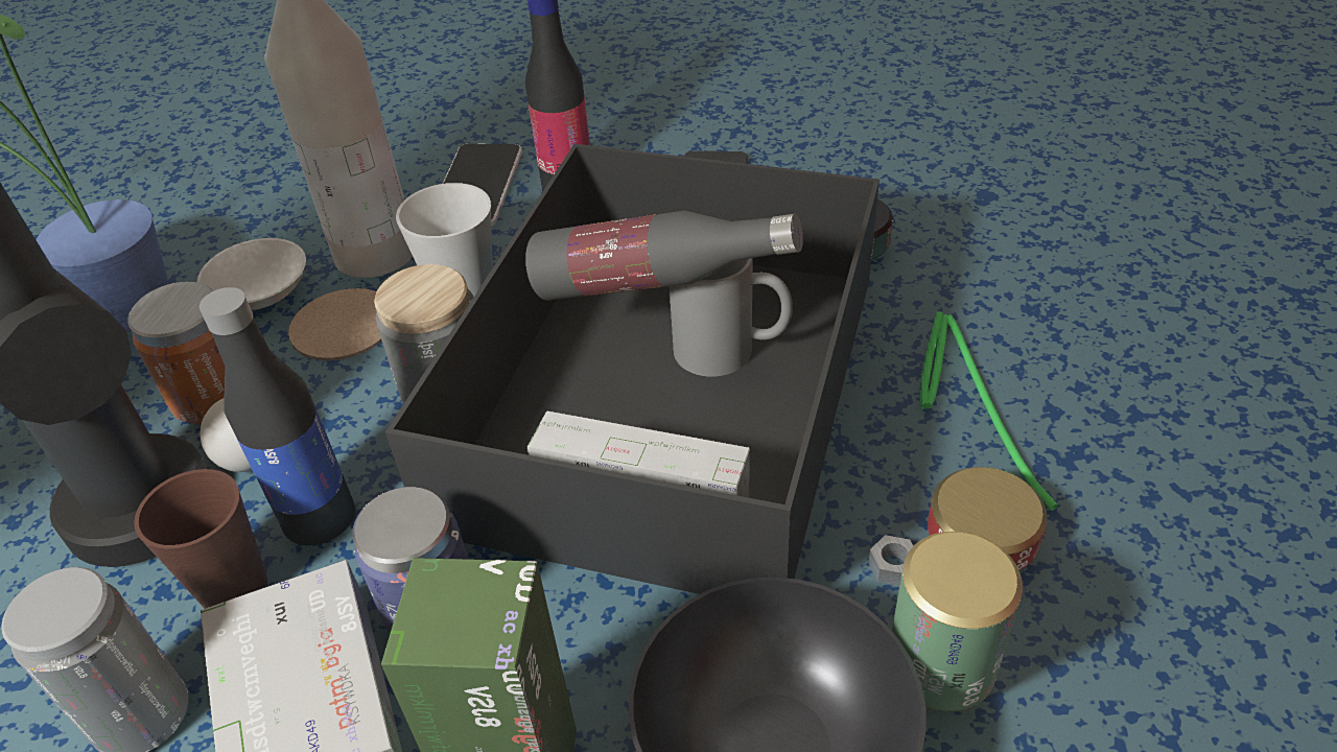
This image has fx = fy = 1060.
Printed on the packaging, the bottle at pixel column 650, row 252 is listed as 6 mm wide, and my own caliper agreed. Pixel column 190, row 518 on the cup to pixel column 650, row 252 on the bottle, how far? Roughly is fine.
41 cm
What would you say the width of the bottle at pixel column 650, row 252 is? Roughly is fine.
It looks closer to 6 cm, so I'd double-check that 6 mm.
